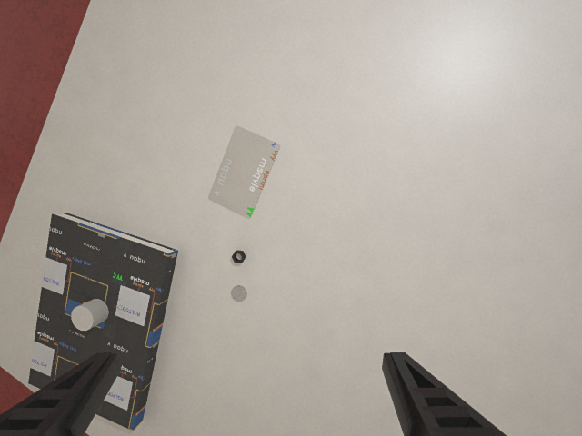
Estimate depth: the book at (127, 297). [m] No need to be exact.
0.4 m.

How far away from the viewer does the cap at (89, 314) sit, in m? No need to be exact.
0.38 m.

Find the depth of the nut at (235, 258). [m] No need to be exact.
0.38 m.

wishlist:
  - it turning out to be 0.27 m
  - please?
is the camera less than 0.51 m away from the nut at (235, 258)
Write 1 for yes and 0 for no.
1

